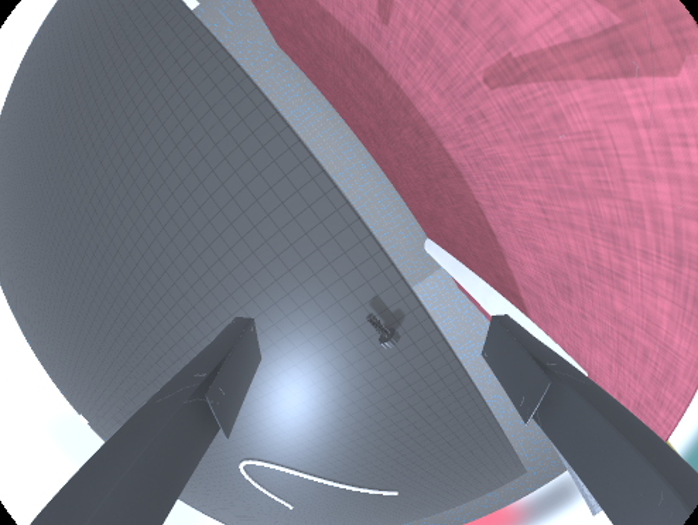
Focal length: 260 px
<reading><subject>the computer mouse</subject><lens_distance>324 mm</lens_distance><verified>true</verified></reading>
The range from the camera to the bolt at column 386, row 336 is 226 mm.
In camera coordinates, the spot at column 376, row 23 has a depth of 211 mm.
